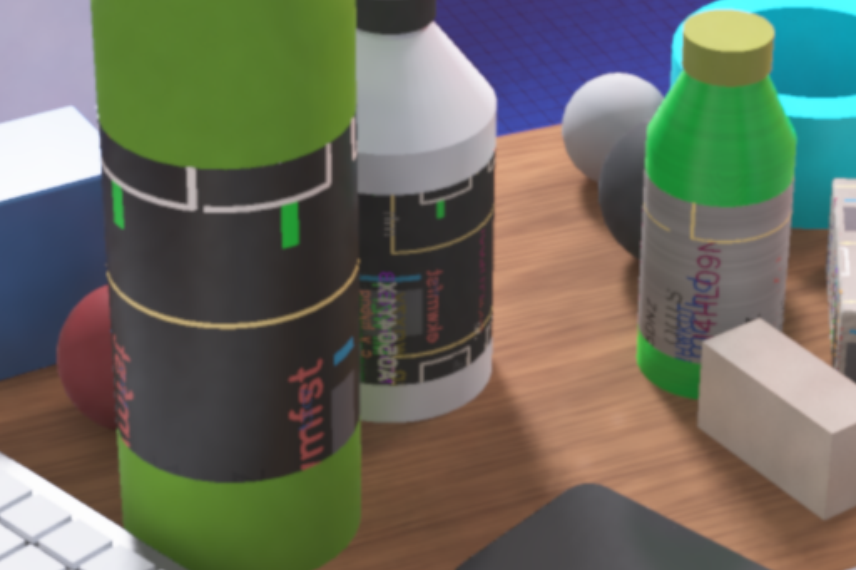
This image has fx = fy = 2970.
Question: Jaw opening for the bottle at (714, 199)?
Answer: 49 millimeters

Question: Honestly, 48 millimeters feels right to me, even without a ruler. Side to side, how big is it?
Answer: 49 millimeters

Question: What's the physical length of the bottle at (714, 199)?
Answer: 112 millimeters

